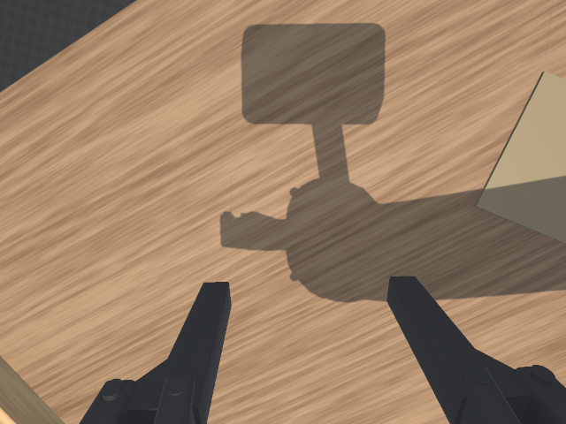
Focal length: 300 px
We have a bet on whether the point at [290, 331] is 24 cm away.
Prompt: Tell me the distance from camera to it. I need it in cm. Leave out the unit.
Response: 19

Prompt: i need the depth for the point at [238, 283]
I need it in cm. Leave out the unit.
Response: 19

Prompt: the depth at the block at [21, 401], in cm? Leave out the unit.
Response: 20

